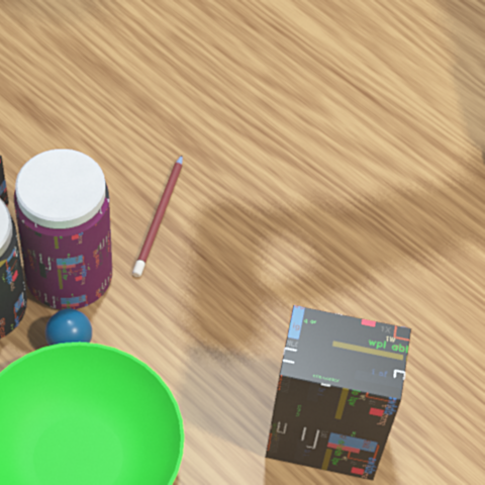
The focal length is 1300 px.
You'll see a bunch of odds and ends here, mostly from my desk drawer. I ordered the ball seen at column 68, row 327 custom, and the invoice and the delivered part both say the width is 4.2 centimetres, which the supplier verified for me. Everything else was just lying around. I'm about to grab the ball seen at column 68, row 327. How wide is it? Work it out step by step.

Actual size ≈ 4.2 cm (given)
Answer: 4.2 cm
